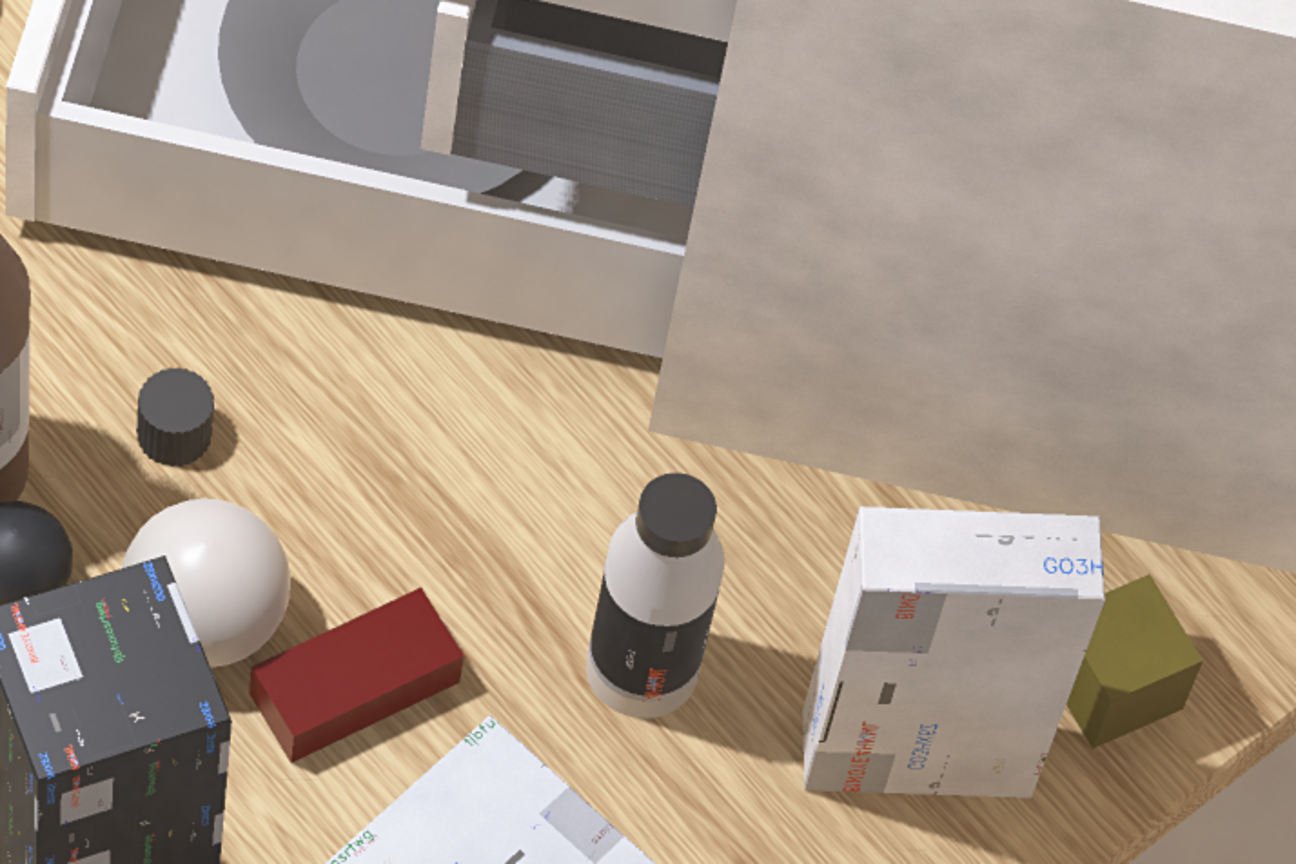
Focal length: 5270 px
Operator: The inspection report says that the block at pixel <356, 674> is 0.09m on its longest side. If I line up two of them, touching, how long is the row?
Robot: That would be 0.18m.
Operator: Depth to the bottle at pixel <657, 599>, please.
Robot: The z-distance from the camera to the bottle at pixel <657, 599> is 2.27m.
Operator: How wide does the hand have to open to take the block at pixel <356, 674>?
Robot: The true width of the block at pixel <356, 674> is 0.05m.
